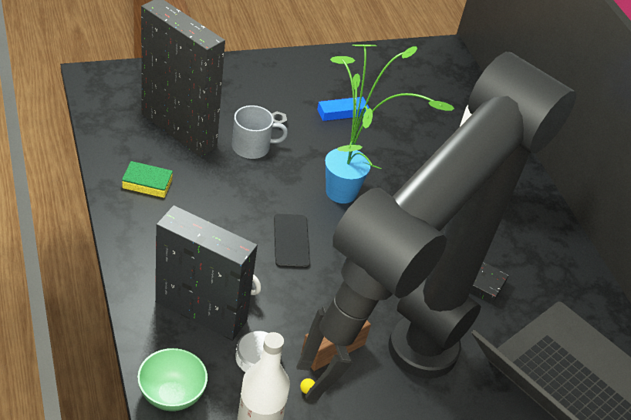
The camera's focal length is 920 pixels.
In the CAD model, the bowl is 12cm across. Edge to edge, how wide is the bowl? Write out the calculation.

Physical size ≈ 12.0 cm (as stated)
Answer: 12.0 cm
